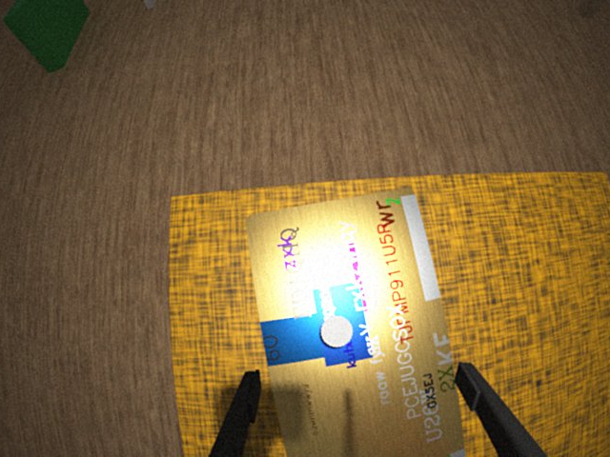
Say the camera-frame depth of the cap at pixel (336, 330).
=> roughly 37.7 centimeters
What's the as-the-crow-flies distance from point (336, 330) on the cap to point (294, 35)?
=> roughly 144.6 centimeters
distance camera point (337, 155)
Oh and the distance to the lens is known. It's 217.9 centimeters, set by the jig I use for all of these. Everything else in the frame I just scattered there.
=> 217.9 centimeters
